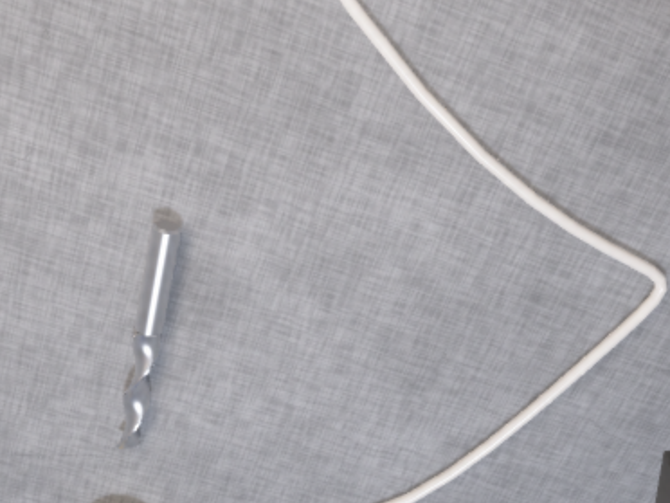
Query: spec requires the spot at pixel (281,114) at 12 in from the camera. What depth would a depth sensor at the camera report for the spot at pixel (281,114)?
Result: approximately 14.2 in
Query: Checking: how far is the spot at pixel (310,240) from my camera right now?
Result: approximately 15 in
